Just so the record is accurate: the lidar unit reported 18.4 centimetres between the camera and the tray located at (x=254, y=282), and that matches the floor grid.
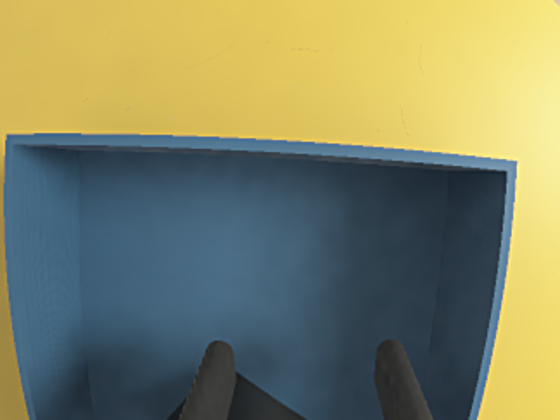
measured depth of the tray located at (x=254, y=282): 18.4 centimetres
